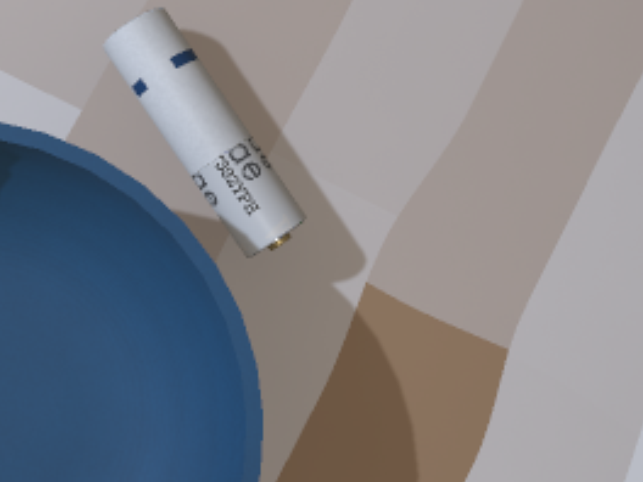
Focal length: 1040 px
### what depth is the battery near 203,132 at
19.8 cm

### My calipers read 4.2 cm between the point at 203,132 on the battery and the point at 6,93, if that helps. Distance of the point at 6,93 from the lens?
20.8 cm

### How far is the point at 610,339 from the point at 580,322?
0.8 cm

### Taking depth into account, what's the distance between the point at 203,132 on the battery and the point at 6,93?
4.2 cm

